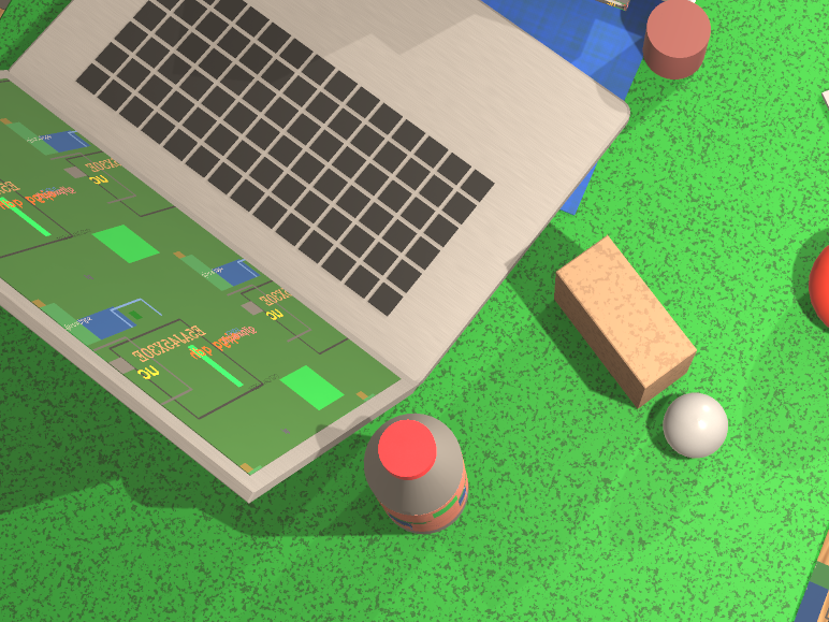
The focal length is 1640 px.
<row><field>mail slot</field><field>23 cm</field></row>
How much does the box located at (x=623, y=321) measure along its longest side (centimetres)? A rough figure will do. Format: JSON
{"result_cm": 9}
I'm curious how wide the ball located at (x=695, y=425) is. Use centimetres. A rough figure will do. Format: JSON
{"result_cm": 4}
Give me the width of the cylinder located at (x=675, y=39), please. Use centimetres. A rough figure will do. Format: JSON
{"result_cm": 4}
